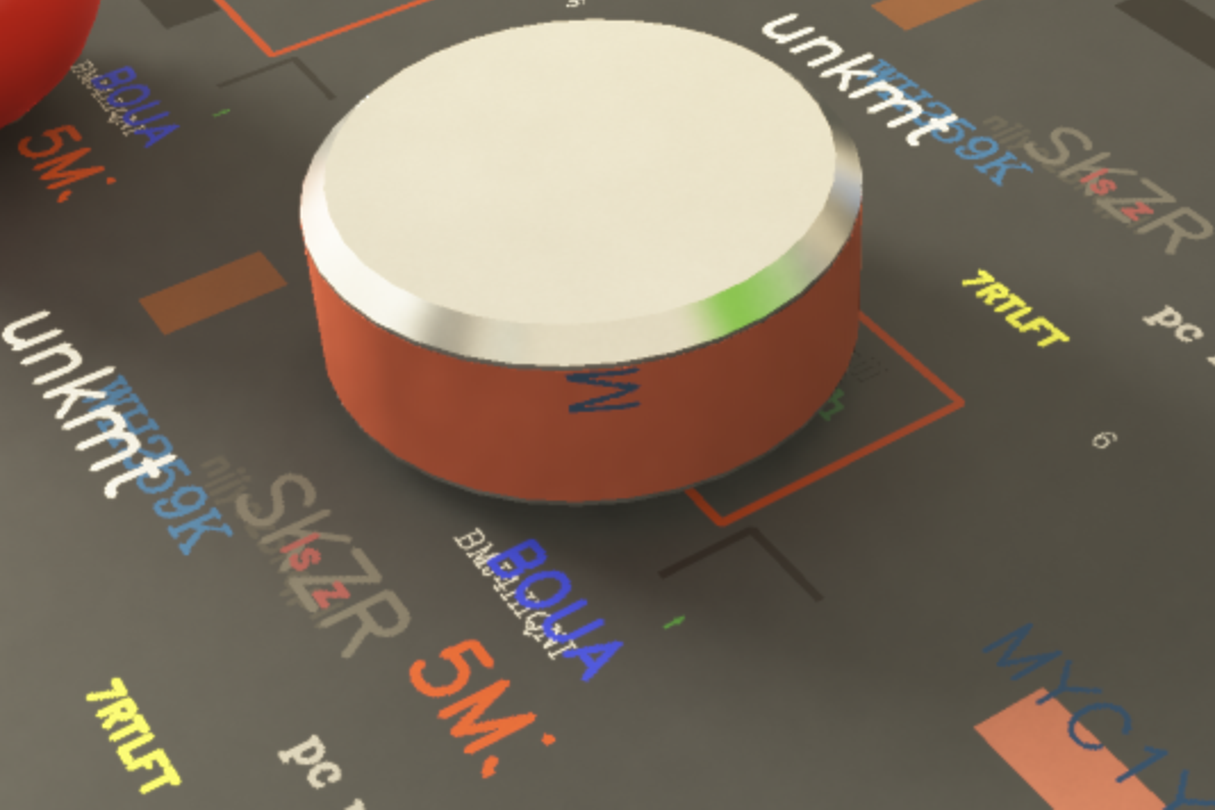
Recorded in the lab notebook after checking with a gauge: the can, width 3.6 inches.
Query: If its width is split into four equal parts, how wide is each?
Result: 0.9 inches
